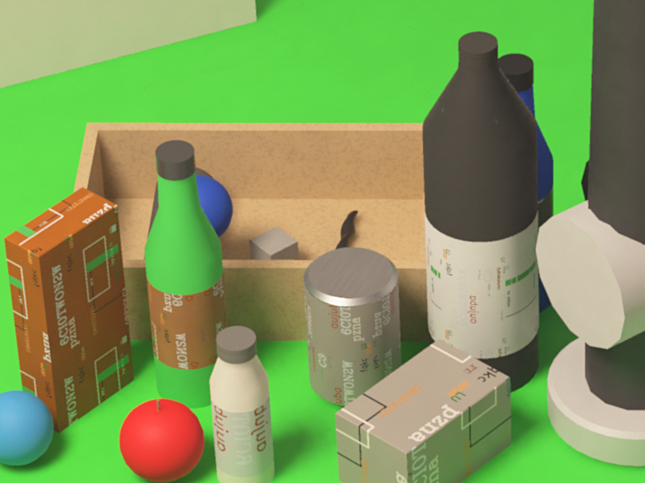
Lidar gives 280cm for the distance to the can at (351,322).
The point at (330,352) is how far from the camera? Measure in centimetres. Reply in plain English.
The camera is 282cm from the point at (330,352).

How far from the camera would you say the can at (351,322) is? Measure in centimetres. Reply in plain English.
280cm, as you mentioned.

